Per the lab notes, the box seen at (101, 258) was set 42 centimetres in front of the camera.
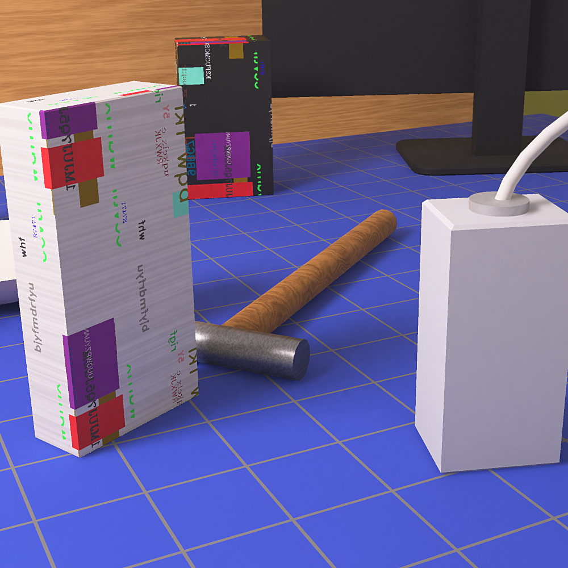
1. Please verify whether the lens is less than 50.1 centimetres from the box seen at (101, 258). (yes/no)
yes
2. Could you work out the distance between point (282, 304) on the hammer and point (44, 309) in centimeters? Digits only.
17.9
